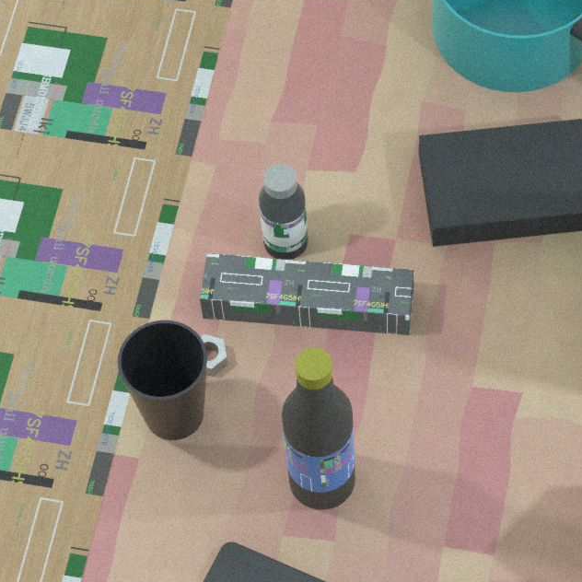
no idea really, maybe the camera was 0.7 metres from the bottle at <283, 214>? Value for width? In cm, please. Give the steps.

Depth ≈ 187.0 cm
Opposite edges: (261, 213), (305, 210)
Apparent span = sqrt((305 - 261)^2 + (213 - 210)^2) = 44 px
Focal length ≈ 2010 px
Physical span = depth * apparent span / focal length = 187.0 * 44 / 2010 = 4.1 cm
